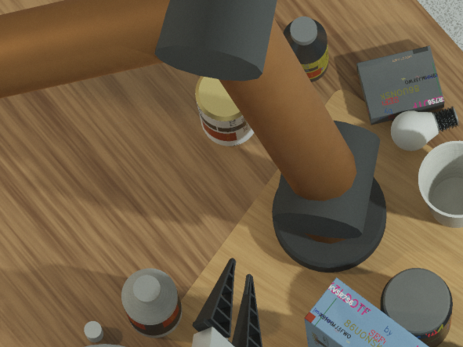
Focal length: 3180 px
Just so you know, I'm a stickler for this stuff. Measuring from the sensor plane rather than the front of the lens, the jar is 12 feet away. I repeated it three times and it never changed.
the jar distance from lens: 12 feet.
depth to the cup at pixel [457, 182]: 12 feet.
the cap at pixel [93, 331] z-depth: 12 feet.
